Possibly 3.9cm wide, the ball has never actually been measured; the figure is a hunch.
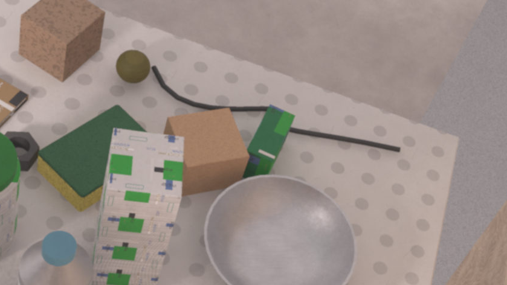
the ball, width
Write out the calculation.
Depth ≈ 124.9 cm
Endpoints: (116, 66), (150, 66)
Span in pixels = 150 - 116 = 34 px
Focal length ≈ 1070 px
True span = depth × span in pixels / focal length = 124.9 × 34 / 1070 = 4.0 cm
